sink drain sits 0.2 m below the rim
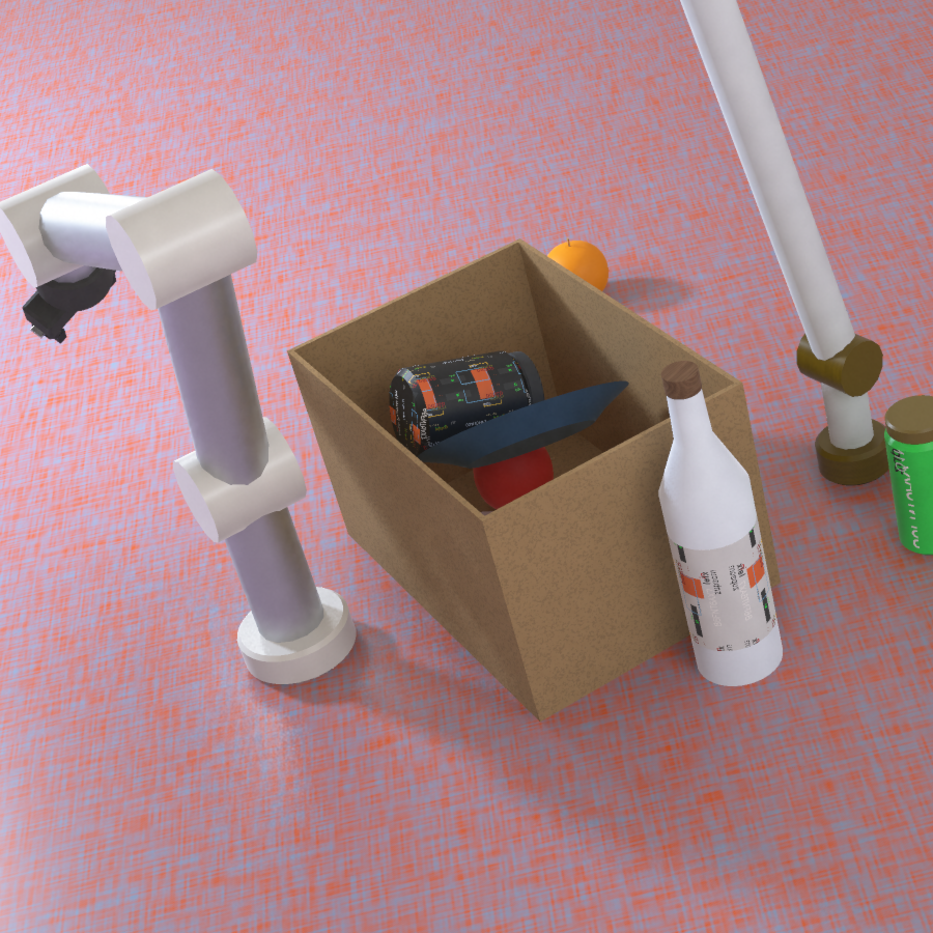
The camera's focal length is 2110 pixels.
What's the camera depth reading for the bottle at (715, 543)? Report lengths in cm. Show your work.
Real size ~ 7.4 cm
Endpoints: (668, 532), (756, 513)
Apparent size = sqrt((756 - 668)**2 + (532 - 513)**2) = 90 px
Distance from the camera = focal length * real size / apparent size = 2110 * 7.4 / 90 = 173.5 cm
